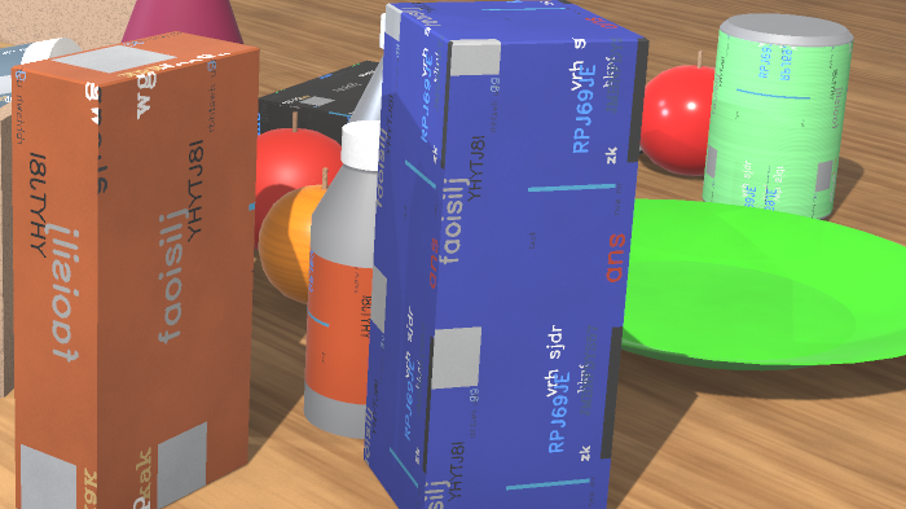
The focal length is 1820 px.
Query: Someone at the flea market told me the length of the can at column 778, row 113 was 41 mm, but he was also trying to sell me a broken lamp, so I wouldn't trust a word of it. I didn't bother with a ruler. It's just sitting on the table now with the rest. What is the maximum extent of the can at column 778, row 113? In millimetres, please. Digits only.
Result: 110
